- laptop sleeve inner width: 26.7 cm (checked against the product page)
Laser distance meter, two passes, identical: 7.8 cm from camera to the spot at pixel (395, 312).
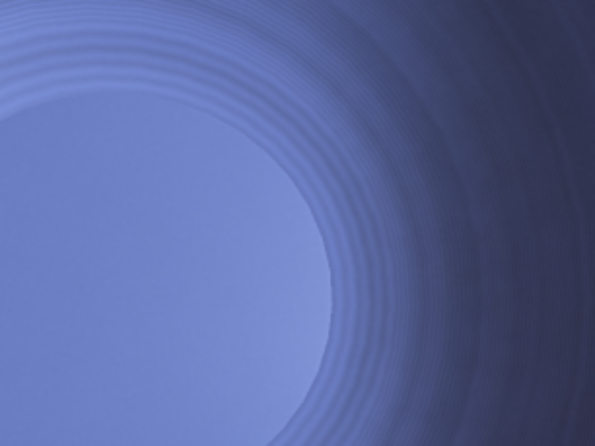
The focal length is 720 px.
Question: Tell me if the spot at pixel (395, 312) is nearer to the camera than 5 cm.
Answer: no

